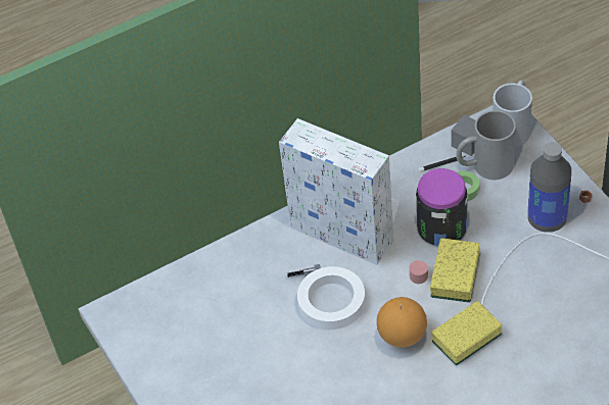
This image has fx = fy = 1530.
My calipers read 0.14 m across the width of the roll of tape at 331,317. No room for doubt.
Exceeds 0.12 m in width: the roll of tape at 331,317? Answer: yes
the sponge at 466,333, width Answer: 0.09 m
